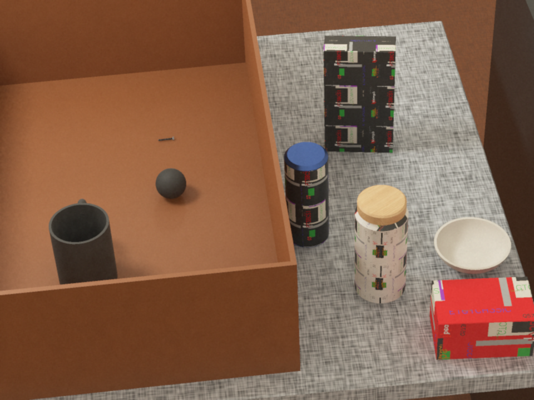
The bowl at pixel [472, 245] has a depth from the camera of 1.7 metres.
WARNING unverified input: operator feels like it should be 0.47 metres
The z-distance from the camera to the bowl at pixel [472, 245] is 1.7 metres.
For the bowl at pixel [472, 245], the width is 0.09 metres.
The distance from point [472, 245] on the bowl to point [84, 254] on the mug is 0.48 metres.
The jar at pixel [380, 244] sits 1.56 metres from the camera.
